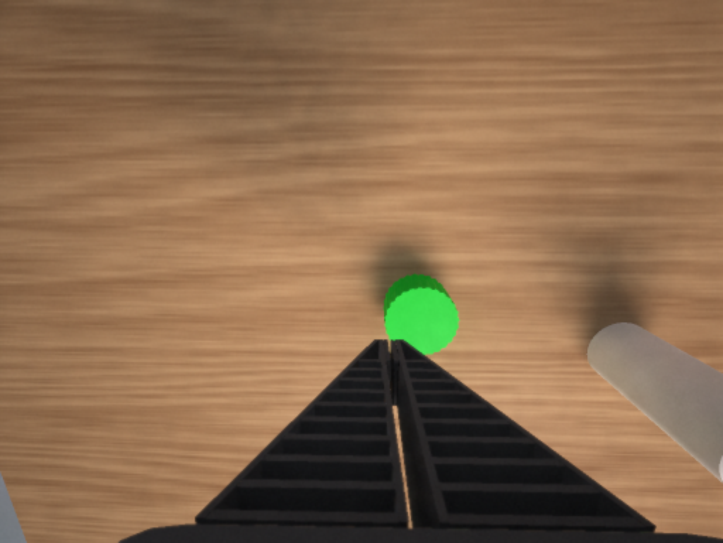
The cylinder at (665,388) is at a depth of 15 cm.
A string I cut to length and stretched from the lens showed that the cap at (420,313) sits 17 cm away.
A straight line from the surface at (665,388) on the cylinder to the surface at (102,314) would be 30 cm long.
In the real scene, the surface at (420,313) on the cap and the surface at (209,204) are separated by 13 cm, point to point.
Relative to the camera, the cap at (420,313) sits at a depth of 17 cm.
